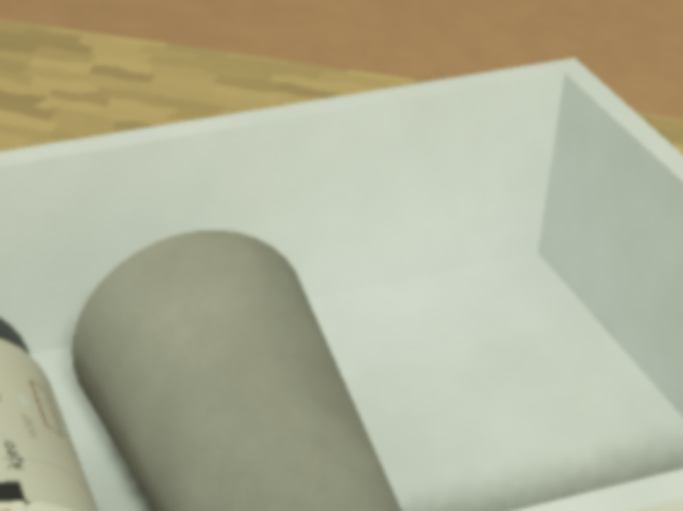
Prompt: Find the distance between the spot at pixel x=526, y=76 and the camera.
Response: 501 mm.

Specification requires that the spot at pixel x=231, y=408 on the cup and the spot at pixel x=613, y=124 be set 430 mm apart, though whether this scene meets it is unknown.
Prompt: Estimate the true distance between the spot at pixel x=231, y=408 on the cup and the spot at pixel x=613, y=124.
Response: 180 mm.

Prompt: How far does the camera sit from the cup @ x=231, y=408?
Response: 366 mm.

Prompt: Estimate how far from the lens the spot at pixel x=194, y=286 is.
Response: 398 mm.

